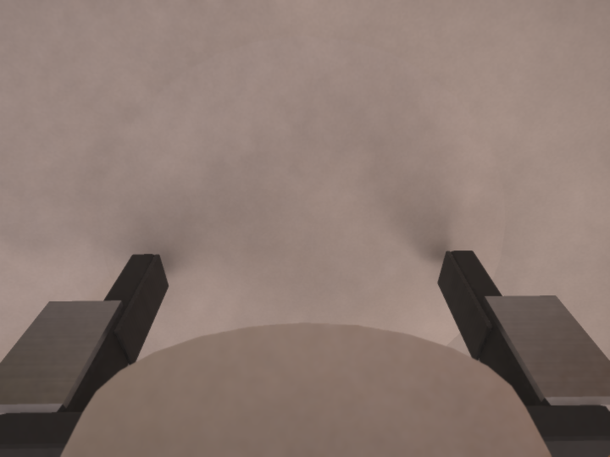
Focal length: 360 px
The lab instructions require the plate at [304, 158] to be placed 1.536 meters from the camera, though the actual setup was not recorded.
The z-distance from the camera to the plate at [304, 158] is 0.098 meters.
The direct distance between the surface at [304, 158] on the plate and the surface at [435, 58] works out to 0.041 meters.
